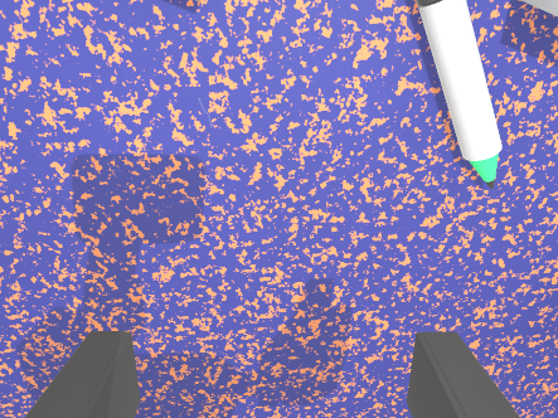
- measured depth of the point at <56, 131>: 17 centimetres
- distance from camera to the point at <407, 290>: 22 centimetres
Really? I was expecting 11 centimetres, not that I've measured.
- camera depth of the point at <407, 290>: 22 centimetres
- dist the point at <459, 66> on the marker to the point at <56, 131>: 16 centimetres
